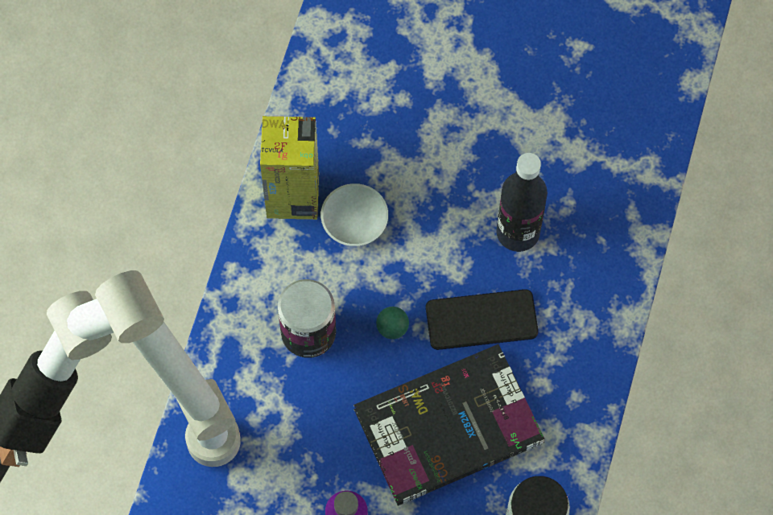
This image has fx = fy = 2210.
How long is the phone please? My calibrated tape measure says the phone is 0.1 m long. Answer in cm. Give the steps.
Actual size ≈ 10.0 cm (your figure)
So the length is 10.0 cm.
